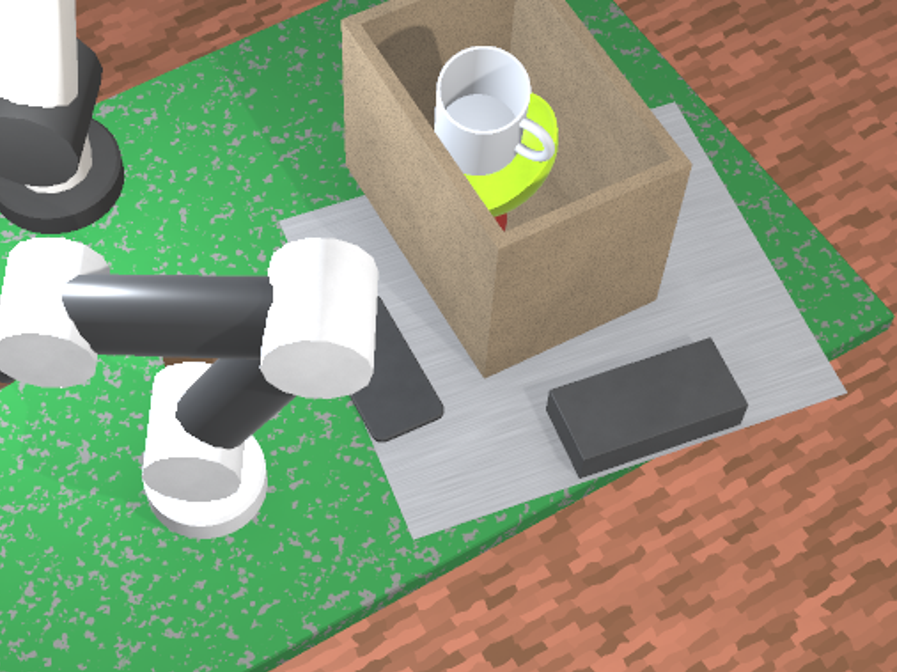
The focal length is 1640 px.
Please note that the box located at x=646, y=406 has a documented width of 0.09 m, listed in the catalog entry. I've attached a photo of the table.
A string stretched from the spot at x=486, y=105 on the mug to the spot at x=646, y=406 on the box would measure 0.34 m.
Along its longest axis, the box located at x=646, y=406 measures 0.18 m.
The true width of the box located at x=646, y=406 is 0.09 m.
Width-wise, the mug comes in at 0.1 m.
